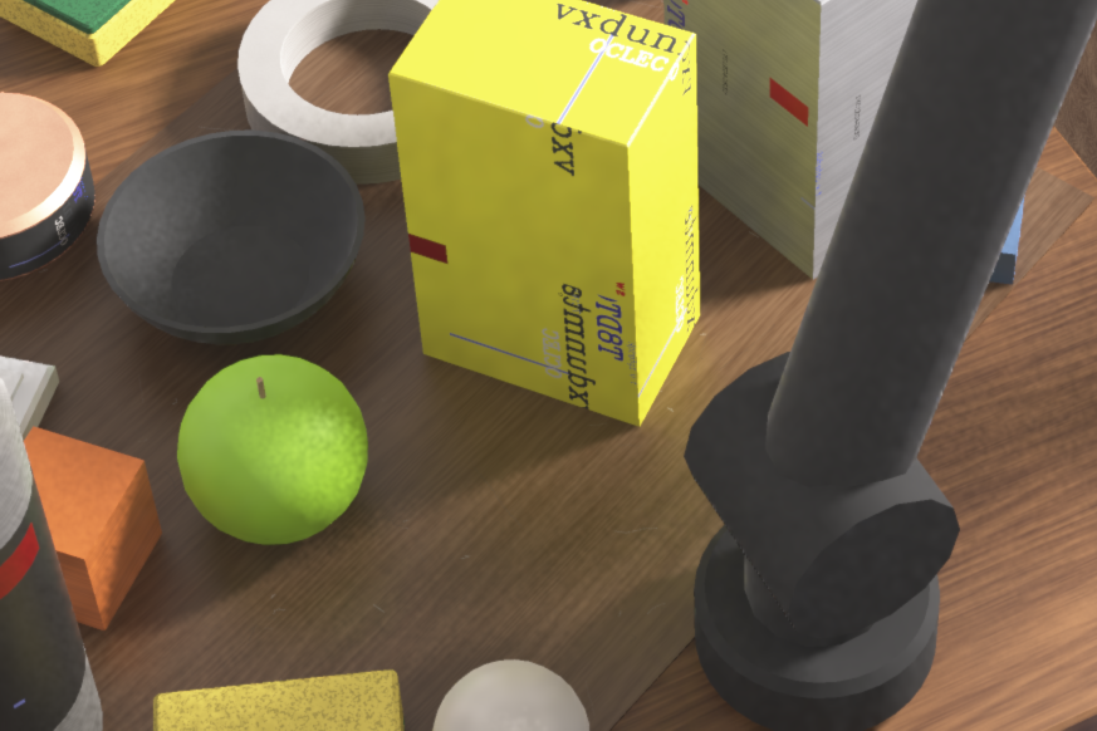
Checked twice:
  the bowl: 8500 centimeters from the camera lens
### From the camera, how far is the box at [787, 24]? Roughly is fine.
~114 centimeters

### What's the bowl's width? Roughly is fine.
~11 centimeters

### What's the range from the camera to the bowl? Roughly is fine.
Roughly 125 centimeters. The 8500 centimeters figure must have the wrong number or unit.

